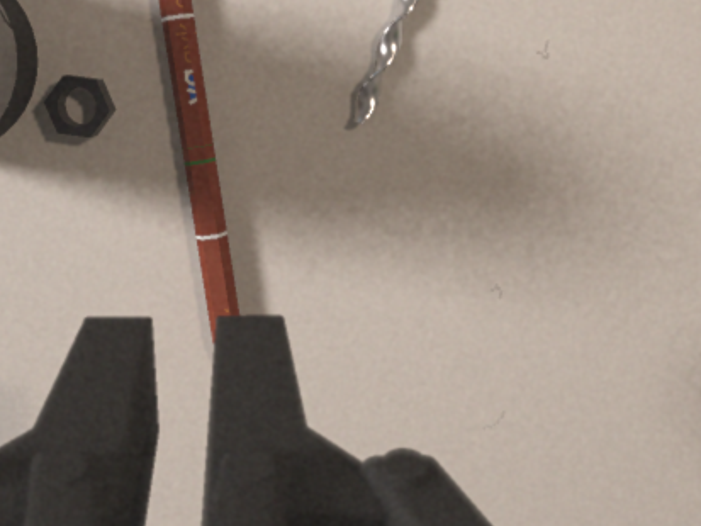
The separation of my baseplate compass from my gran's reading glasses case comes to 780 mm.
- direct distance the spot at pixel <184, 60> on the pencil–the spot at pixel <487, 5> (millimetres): 67
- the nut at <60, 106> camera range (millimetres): 207
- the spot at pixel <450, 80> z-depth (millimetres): 213
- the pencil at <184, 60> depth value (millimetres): 204
